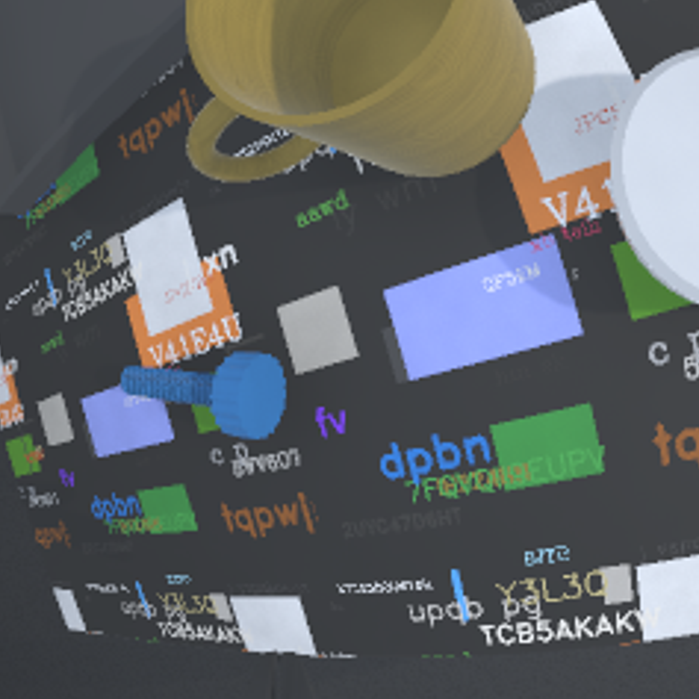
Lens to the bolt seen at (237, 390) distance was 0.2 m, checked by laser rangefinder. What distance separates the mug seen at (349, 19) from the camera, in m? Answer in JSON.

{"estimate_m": 0.191}

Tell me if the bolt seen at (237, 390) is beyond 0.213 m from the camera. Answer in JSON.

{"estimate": false}

